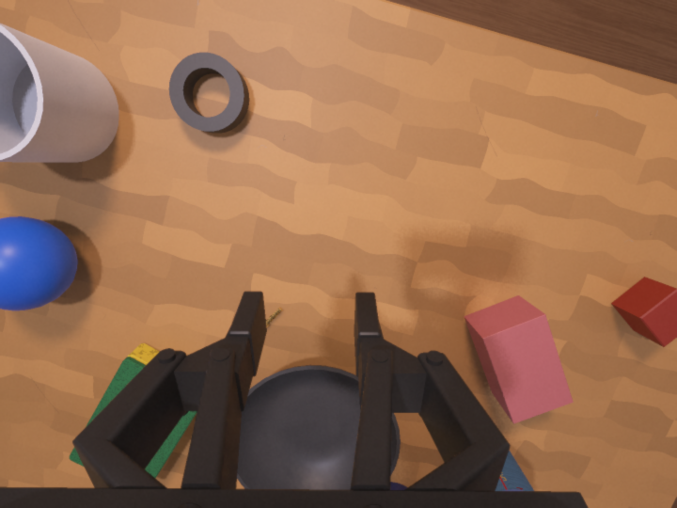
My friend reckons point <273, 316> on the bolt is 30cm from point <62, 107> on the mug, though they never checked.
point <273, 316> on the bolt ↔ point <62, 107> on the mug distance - 19.8cm.
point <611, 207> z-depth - 31.4cm.
